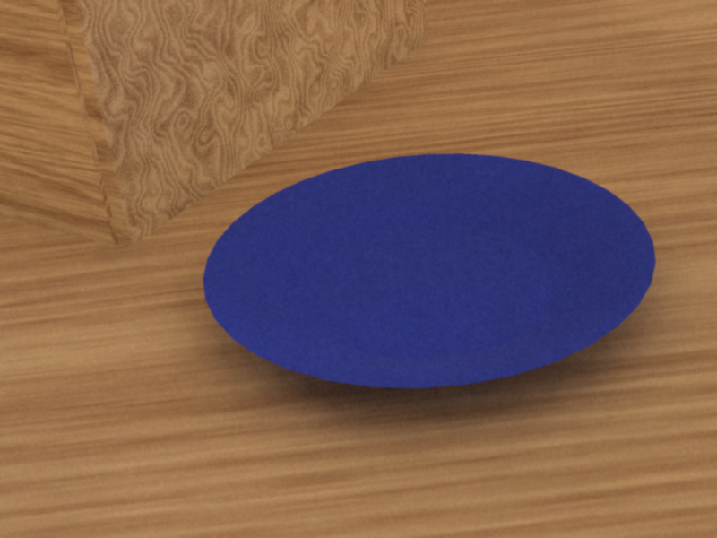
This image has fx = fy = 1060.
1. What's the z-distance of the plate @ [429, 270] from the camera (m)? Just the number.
0.491
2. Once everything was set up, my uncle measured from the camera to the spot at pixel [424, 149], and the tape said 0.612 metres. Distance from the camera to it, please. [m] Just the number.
0.612
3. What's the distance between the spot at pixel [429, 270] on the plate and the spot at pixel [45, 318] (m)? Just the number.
0.18
